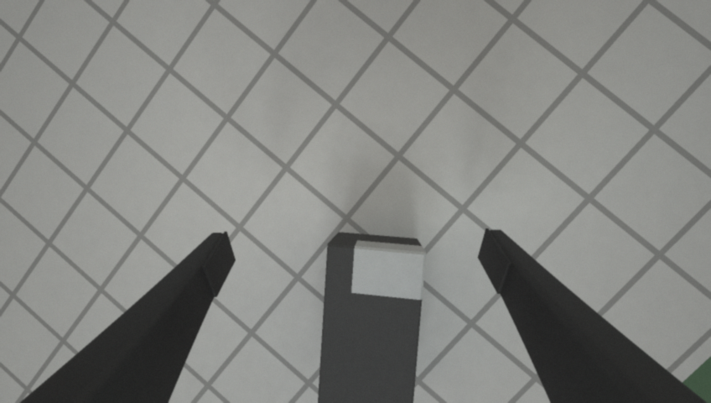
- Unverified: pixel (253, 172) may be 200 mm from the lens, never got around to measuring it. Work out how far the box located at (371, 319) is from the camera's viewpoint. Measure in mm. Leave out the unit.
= 103
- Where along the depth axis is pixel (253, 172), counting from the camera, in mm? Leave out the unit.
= 134
